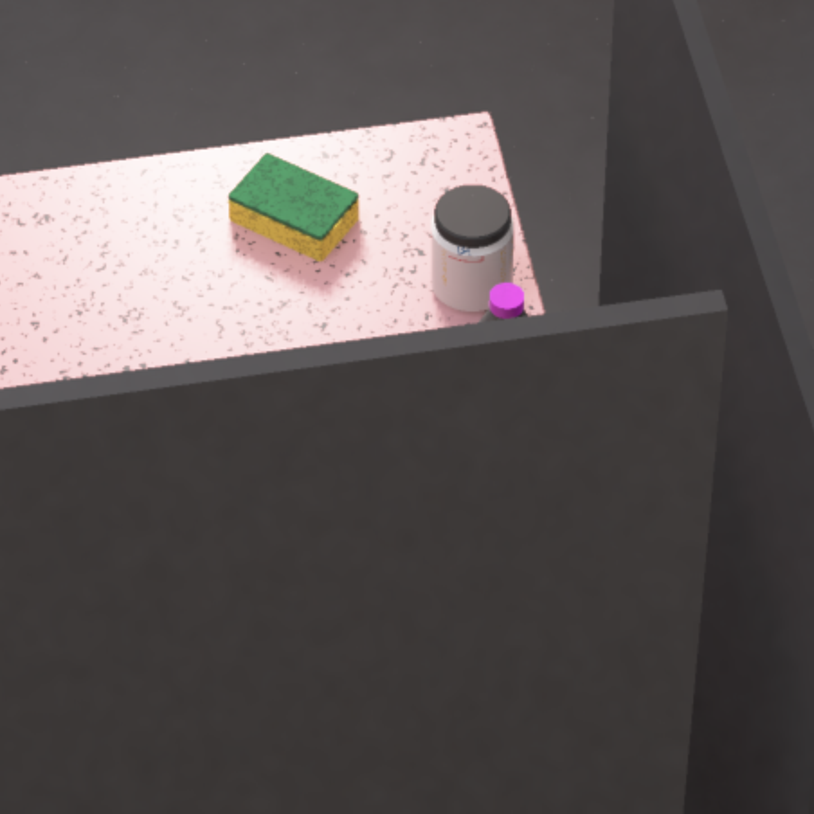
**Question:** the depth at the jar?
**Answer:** 339 cm

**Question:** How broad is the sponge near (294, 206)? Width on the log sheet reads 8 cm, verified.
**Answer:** 8 cm

